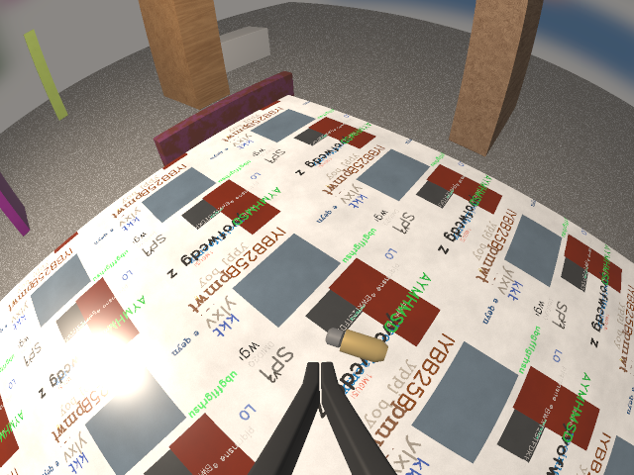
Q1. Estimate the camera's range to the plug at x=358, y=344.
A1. 241 mm, roughly.

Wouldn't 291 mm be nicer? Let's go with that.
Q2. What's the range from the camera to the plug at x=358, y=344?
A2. 241 mm from the camera.

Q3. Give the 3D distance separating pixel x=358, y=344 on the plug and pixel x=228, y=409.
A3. Somewhere around 117 mm.

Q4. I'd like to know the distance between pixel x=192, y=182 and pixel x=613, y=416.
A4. roughly 562 mm

